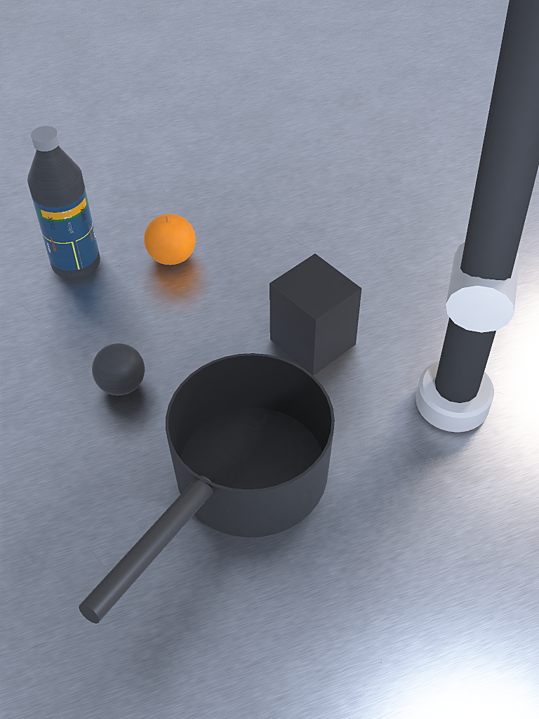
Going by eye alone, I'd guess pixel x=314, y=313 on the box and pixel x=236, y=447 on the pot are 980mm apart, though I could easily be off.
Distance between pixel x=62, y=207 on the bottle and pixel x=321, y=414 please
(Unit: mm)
403mm
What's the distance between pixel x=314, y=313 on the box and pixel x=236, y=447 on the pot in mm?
171mm
